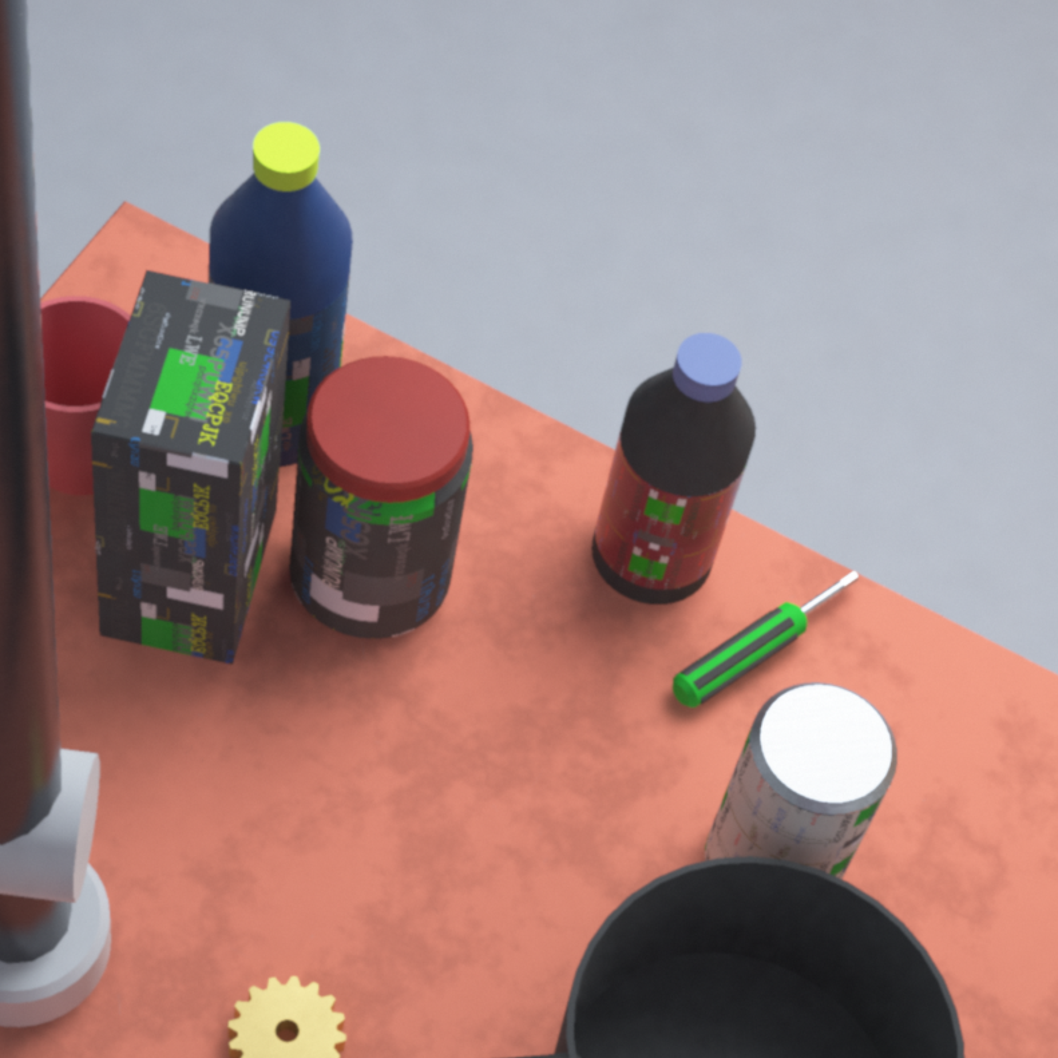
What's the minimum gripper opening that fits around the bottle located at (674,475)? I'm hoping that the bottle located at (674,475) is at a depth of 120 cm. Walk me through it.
Depth ≈ 122.1 cm
Opposite edges: (616, 447), (737, 488)
Apparent size = √((737 − 616)² + (488 − 447)²) = 128 px
Focal length ≈ 2560 px
True size = depth × apparent size ÷ focal length = 122.1 × 128 ÷ 2560 = 6.1 cm
